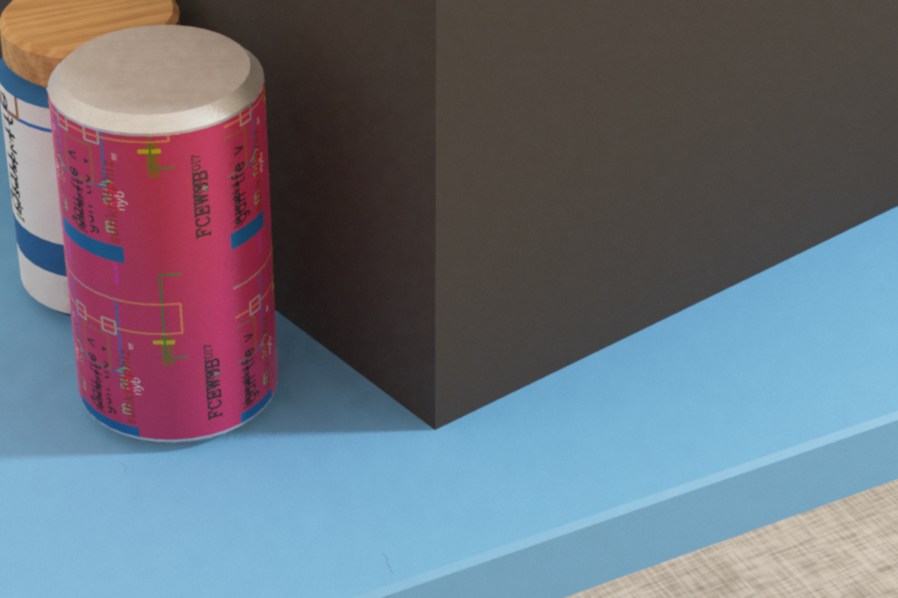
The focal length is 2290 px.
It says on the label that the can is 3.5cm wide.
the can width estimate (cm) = 3.5
